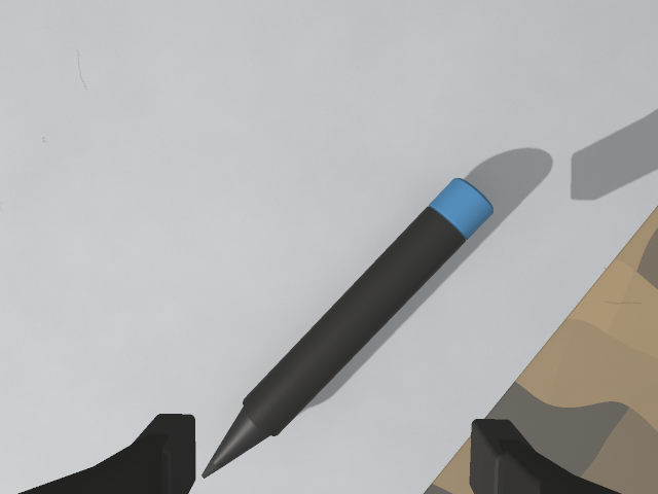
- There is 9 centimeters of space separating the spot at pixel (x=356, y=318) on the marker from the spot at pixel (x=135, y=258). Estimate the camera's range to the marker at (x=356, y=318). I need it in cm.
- 16.4 centimeters
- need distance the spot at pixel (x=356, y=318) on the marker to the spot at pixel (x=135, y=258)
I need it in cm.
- 9 centimeters
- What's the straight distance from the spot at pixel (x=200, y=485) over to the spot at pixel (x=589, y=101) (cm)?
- 21.4 centimeters
